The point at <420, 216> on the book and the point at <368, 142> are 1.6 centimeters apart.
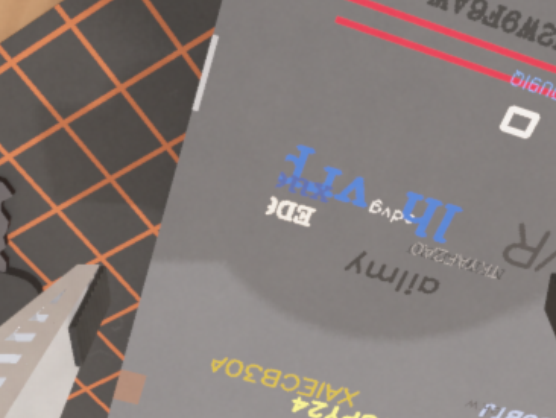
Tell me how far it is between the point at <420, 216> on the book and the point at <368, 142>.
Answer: 1.6 centimeters
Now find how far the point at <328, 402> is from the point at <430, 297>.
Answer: 3.1 centimeters
